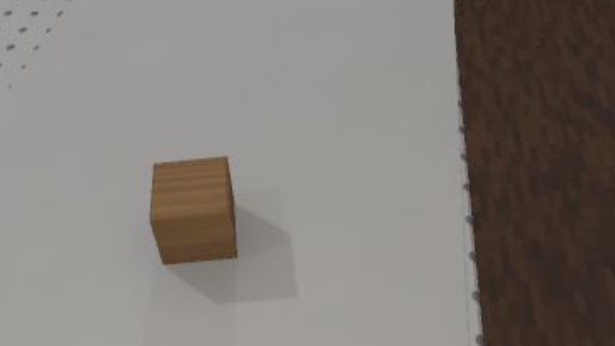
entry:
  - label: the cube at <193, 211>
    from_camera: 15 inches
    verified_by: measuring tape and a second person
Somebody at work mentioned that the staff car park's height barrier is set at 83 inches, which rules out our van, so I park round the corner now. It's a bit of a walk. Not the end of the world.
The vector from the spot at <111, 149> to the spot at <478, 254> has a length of 40 inches.
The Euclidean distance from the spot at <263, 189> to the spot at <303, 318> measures 4 inches.
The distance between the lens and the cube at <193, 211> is 15 inches.
